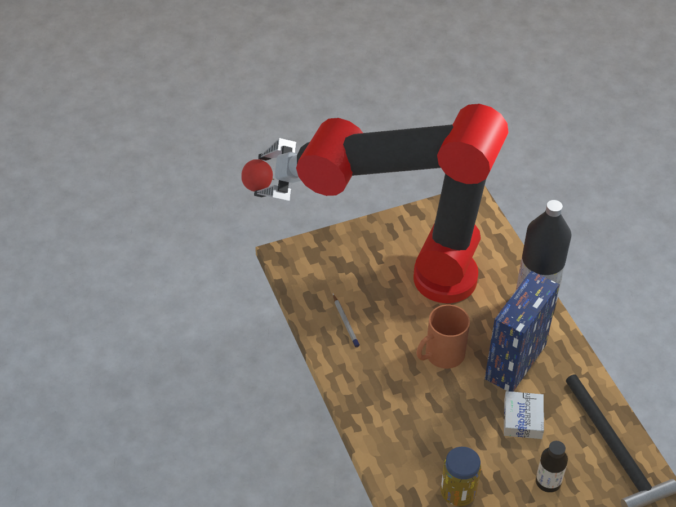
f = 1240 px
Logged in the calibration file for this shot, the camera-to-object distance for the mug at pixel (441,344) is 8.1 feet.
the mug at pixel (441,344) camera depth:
8.1 feet
